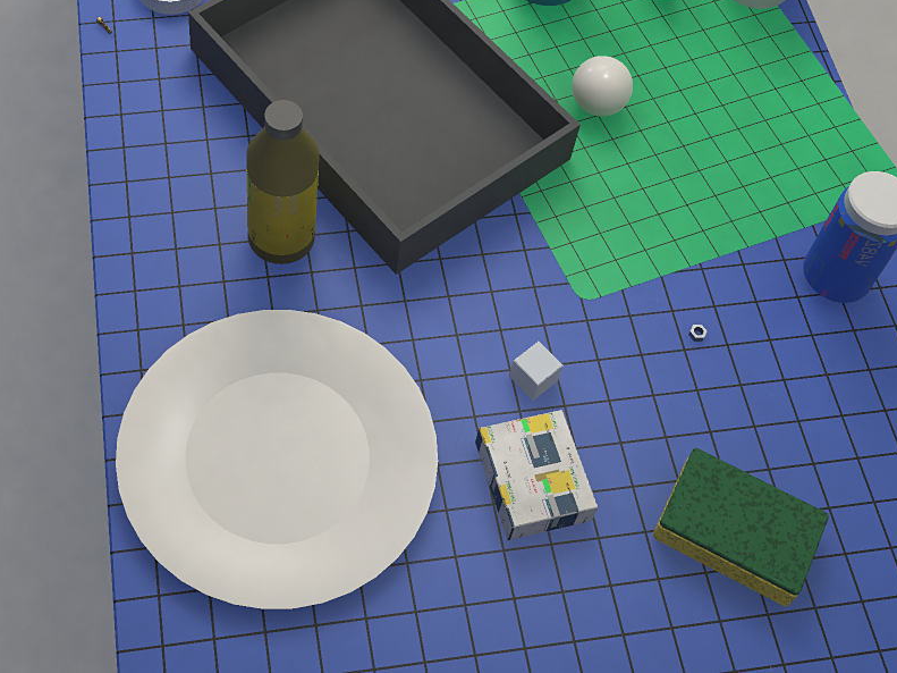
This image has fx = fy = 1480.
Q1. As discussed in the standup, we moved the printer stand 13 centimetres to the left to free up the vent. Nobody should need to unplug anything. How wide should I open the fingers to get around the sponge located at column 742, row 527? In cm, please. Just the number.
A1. 8

